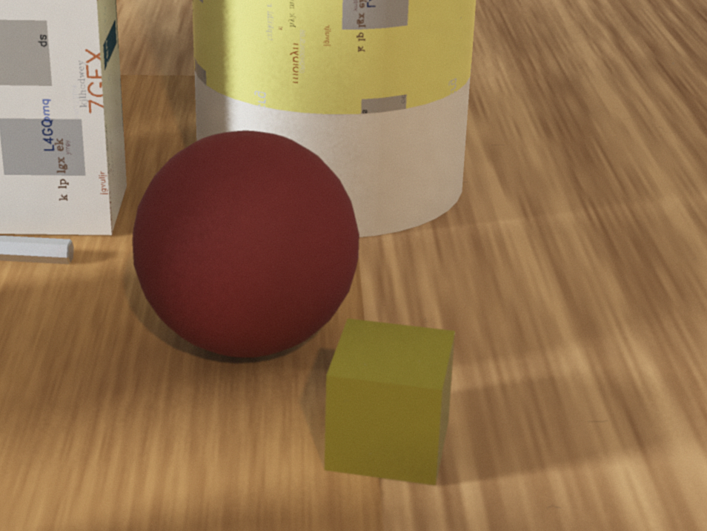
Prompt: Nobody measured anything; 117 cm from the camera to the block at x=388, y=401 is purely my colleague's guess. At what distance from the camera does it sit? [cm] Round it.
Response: 28 cm

